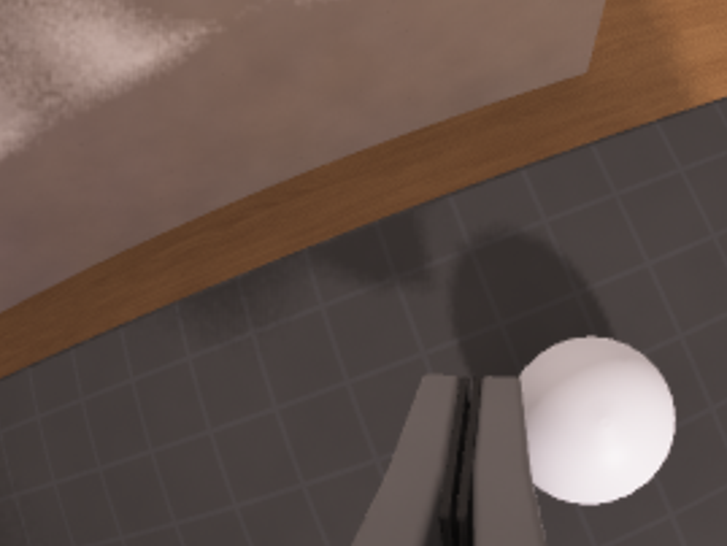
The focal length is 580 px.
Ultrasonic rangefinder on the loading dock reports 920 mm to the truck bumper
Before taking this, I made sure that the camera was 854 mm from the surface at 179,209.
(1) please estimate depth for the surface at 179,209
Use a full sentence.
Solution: The surface at 179,209 has a depth from the camera of 854 mm.
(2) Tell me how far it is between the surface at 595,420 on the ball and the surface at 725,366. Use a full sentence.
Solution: From the surface at 595,420 on the ball to the surface at 725,366 it is 61 mm.
